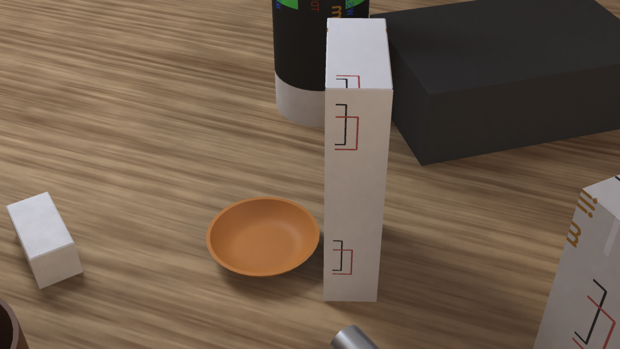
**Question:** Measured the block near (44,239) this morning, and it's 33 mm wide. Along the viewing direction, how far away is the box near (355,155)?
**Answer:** about 426 mm

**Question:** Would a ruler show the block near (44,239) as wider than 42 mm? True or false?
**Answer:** false

